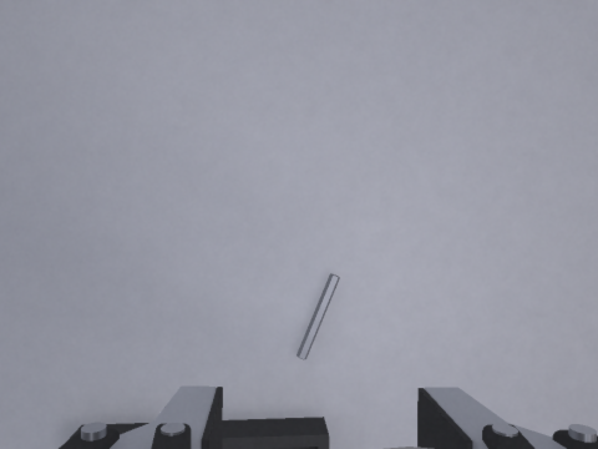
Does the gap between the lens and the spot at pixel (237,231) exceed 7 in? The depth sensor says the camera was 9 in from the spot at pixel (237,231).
Yes

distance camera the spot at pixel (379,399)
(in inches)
9 in

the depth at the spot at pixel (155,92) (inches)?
9 in

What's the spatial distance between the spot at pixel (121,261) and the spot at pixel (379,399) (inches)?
6 in

